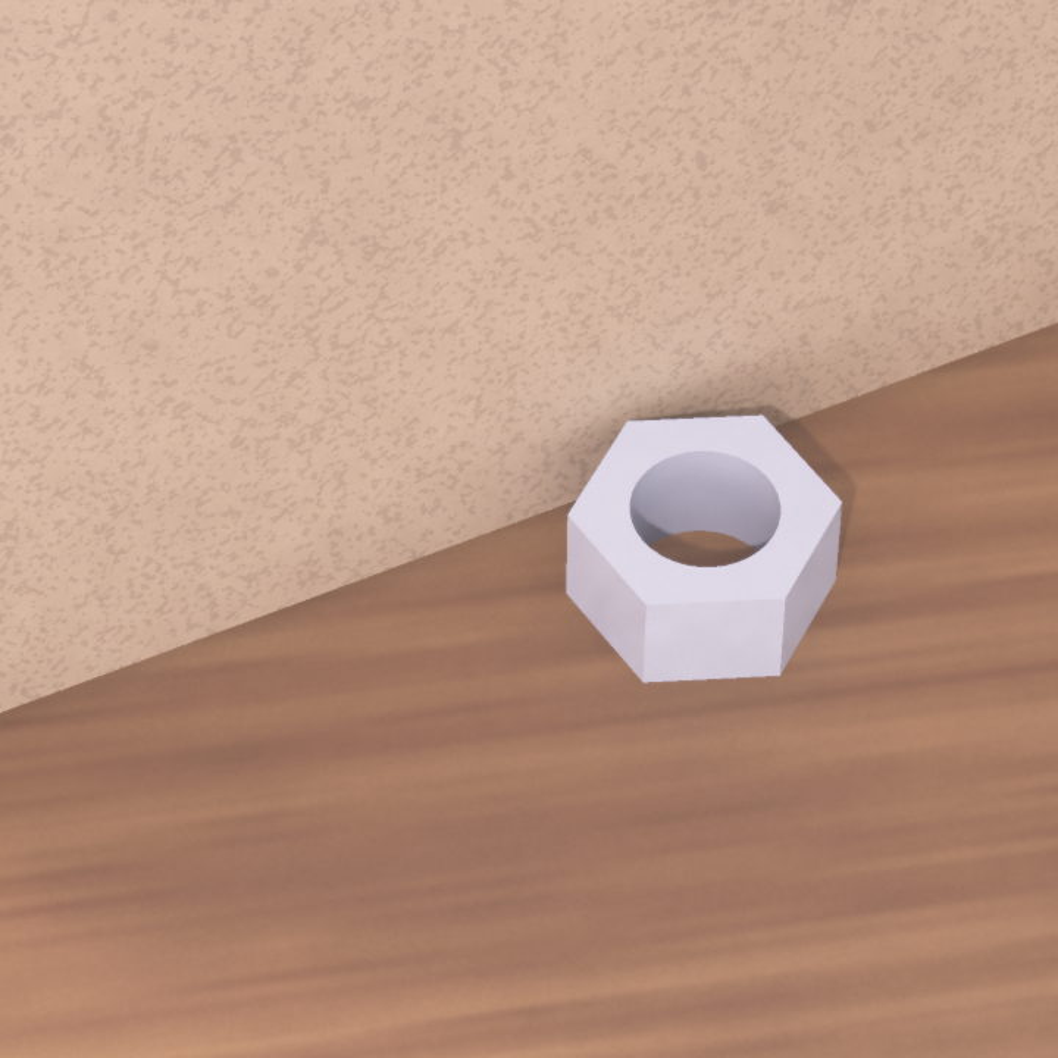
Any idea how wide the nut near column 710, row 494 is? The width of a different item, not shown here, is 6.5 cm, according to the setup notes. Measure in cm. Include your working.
Distance from the camera ≈ 69.2 cm
Edges: (567, 548), (836, 548)
Size in the image = 836 - 567 = 269 px
Focal length ≈ 5140 px
Actual size = distance from the camera × size in the image / focal length = 69.2 × 269 / 5140 = 3.6 cm
